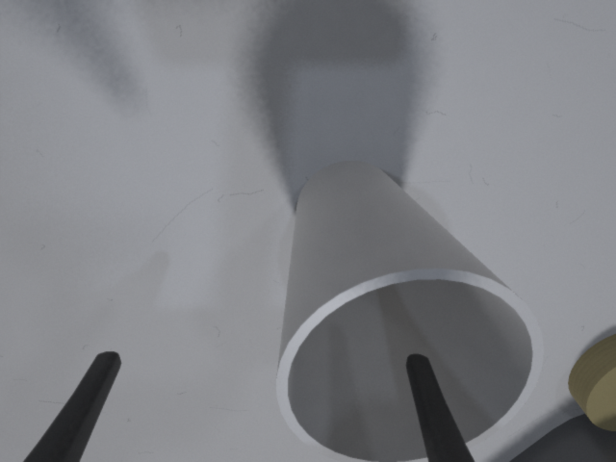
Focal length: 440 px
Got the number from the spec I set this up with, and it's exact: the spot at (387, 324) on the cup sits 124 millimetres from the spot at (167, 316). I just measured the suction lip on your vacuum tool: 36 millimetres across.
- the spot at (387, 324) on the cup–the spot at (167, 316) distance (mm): 124
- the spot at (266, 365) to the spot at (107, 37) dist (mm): 187
